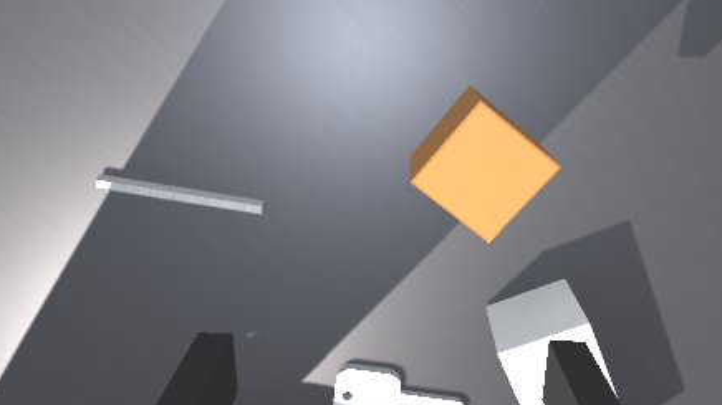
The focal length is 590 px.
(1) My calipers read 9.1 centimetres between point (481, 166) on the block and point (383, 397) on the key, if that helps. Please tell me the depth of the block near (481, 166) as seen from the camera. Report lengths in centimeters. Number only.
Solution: 14.1
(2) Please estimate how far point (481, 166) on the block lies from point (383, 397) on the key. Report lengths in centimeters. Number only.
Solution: 9.1
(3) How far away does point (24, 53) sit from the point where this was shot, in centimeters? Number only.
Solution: 16.6
